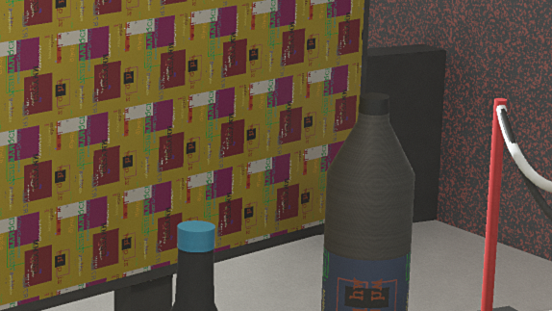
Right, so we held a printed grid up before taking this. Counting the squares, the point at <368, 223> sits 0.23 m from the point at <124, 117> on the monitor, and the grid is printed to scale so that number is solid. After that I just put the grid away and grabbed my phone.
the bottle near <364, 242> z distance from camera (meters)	1.76
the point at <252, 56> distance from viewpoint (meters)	1.77
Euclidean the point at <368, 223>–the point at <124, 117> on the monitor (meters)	0.23
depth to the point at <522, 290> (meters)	4.09
